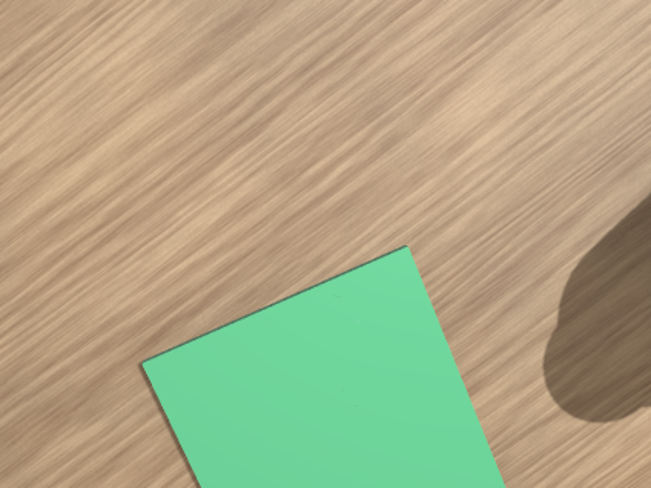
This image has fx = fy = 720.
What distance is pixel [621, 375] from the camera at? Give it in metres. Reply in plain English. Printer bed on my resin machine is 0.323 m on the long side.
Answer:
The depth is 0.199 m.
